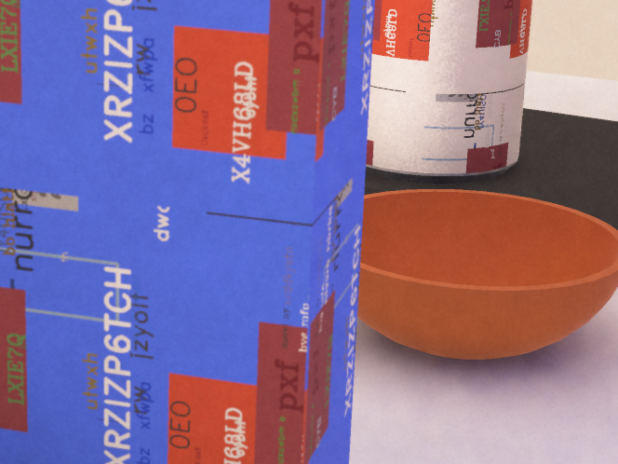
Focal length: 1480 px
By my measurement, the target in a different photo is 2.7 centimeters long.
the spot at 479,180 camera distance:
56.7 centimeters
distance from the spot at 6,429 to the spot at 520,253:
24.8 centimeters
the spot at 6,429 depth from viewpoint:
23.8 centimeters
